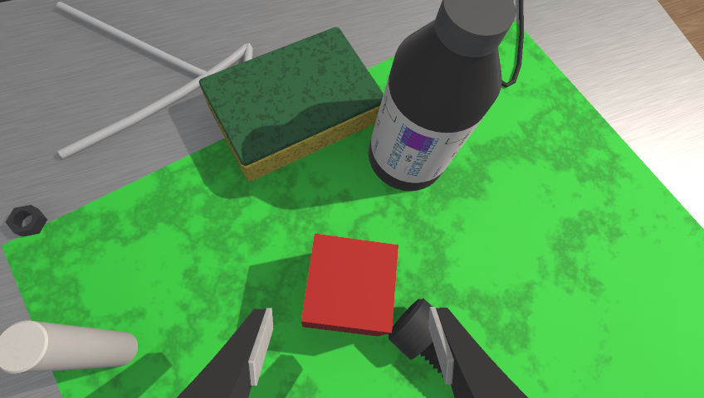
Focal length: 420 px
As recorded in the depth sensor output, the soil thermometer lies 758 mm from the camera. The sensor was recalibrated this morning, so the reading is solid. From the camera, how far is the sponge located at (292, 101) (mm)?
Approximately 268 mm

